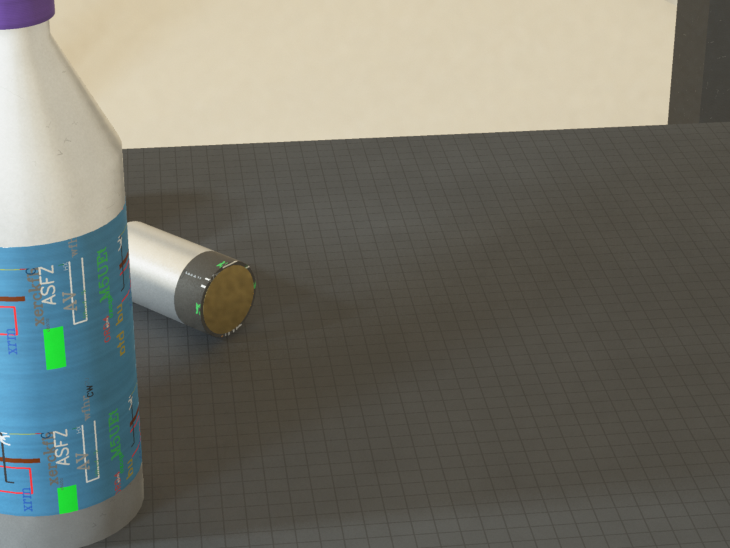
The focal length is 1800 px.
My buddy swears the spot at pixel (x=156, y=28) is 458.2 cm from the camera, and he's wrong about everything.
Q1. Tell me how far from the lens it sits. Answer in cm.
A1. 351.6 cm

